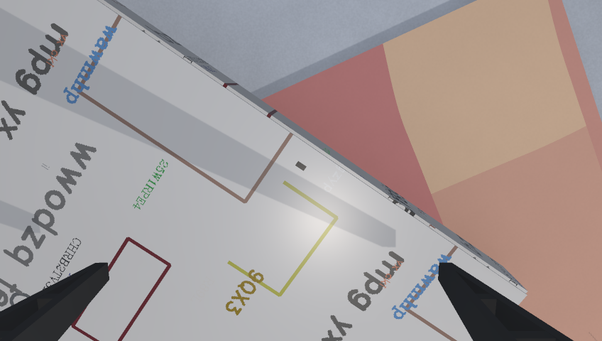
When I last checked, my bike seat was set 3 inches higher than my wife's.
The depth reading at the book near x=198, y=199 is 6 inches.
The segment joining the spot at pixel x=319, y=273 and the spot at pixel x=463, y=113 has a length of 3 inches.
